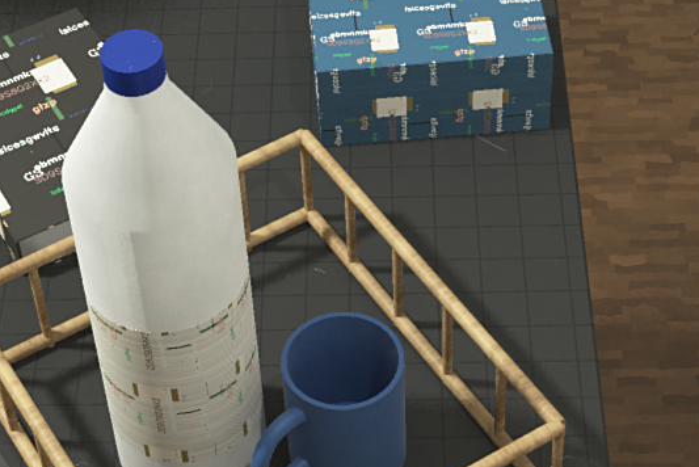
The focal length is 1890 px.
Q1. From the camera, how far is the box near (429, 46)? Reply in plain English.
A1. I'd estimate 1233 mm.

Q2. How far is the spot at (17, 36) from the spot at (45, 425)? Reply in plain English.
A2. I'd say 378 mm.

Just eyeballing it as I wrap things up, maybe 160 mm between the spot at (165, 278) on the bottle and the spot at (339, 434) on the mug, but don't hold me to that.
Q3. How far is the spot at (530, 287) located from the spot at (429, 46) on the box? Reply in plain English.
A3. The distance is about 174 mm.

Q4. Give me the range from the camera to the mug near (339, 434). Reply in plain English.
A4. It's about 1040 mm away.

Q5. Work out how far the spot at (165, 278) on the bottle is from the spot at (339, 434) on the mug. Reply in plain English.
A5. Approximately 158 mm.

